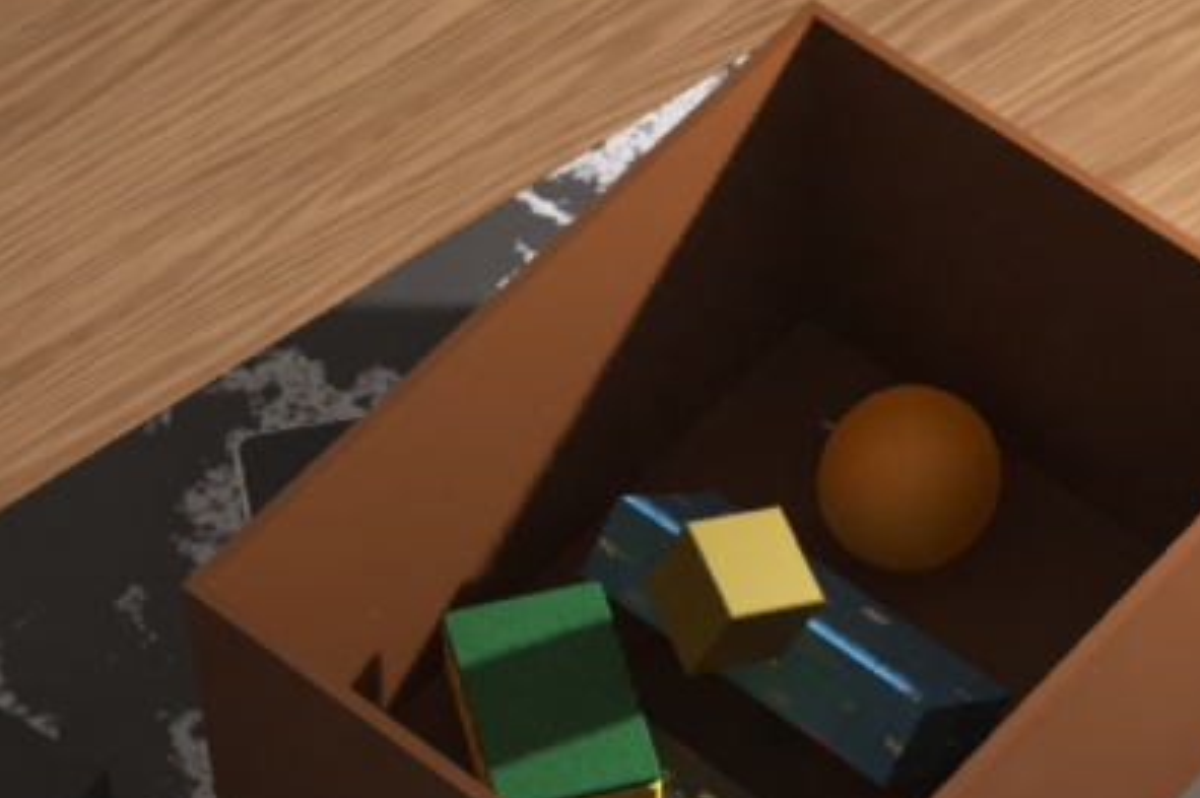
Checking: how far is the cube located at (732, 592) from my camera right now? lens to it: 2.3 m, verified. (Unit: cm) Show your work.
Depth = 230.0 cm (as stated)
Answer: 230.0 cm
